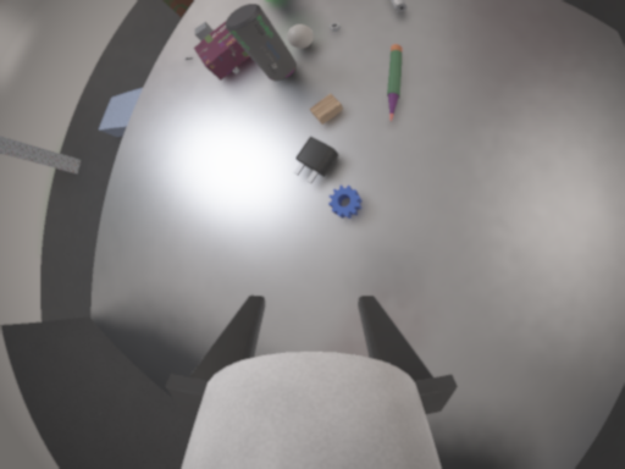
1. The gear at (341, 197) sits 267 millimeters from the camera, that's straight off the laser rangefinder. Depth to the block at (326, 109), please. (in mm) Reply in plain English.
Measured from the camera, the block at (326, 109) is 277 millimeters away.
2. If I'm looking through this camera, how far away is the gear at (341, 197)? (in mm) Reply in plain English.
The depth of the gear at (341, 197) is 267 millimeters.
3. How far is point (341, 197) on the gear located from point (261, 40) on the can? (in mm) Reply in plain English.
The straight-line distance between point (341, 197) on the gear and point (261, 40) on the can is 205 millimeters.
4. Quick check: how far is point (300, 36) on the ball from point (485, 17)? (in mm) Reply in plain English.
A string stretched from point (300, 36) on the ball to point (485, 17) would measure 281 millimeters.
